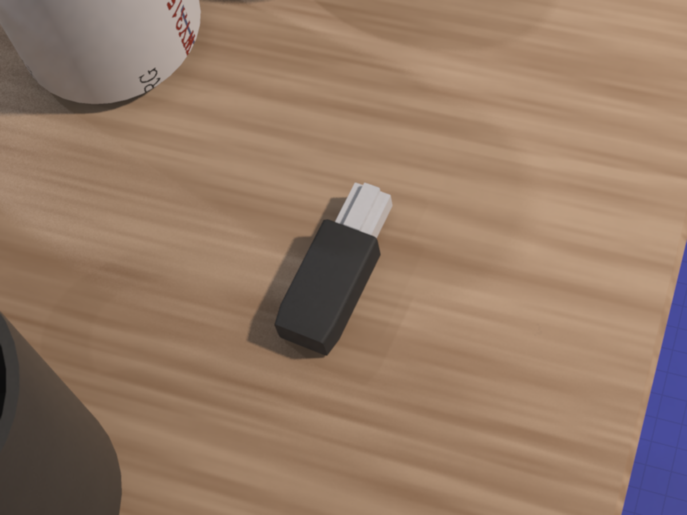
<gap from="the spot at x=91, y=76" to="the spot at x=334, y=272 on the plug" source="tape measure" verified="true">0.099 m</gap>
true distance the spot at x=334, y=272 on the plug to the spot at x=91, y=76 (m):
0.099
